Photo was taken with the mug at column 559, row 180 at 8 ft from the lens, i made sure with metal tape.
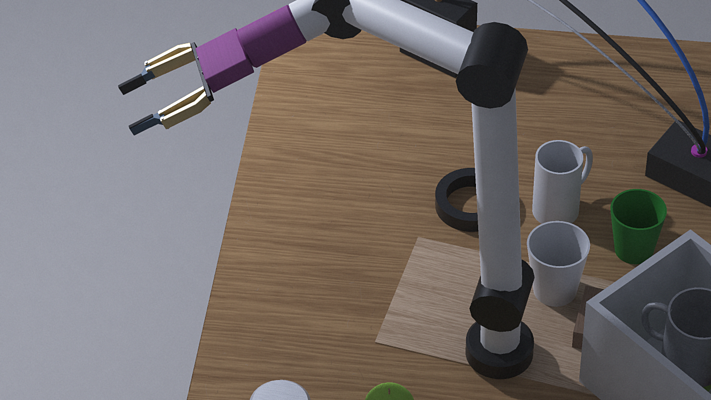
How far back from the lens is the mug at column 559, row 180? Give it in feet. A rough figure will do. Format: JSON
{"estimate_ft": 8}

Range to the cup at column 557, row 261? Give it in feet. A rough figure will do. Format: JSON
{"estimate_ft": 8}

